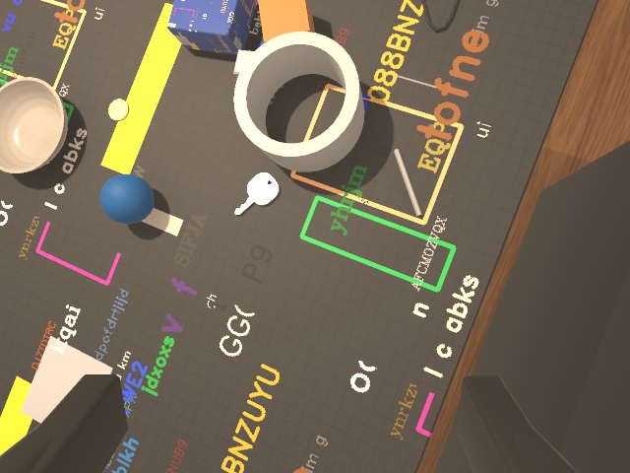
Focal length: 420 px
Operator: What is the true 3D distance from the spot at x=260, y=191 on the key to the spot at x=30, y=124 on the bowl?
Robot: Close to 10 inches.
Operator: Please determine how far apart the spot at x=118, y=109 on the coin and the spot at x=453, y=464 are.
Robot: They're about 40 inches apart.
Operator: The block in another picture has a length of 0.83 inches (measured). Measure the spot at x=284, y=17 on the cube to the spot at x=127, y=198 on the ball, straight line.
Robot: Roughly 8 inches in a straight line.
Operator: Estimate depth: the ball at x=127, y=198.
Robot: Its depth is about 13 inches.
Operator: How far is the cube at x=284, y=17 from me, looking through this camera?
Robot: I'd say 13 inches.
